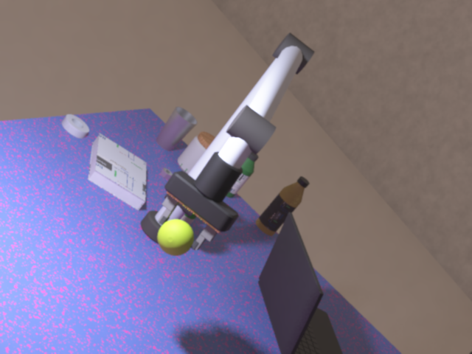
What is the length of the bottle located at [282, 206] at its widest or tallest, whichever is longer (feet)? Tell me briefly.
around 0.6 ft
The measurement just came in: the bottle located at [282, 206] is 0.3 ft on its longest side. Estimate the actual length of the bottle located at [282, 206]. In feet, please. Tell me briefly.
0.3 ft end to end.
